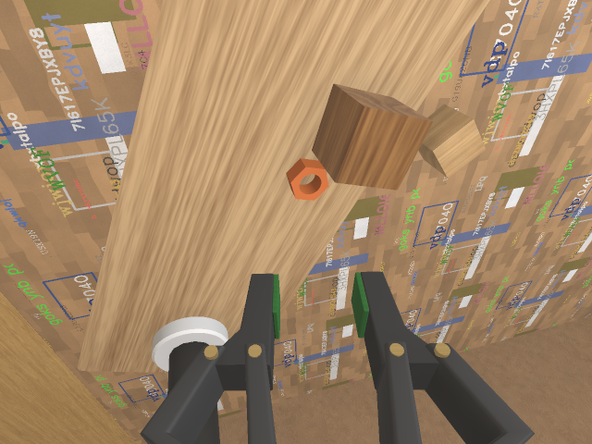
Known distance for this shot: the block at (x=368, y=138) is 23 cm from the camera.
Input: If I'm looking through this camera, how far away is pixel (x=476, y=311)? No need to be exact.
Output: roughly 56 cm
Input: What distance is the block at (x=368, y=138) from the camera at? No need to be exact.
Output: 23 cm
